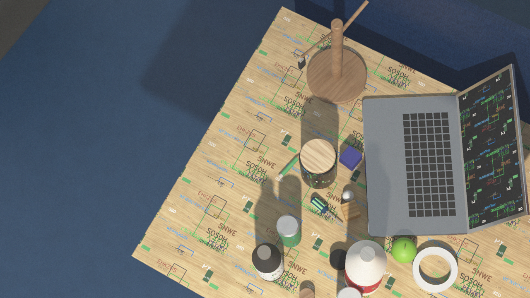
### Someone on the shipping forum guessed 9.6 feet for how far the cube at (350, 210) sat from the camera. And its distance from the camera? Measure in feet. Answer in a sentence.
The camera sees the cube at (350, 210) at a depth of 6.9 feet.

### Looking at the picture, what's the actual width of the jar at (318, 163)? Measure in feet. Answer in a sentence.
The span of the jar at (318, 163) from edge to edge is 0.3 feet.

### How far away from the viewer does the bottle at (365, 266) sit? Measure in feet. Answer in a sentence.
The camera is separated from the bottle at (365, 266) by 6 feet.

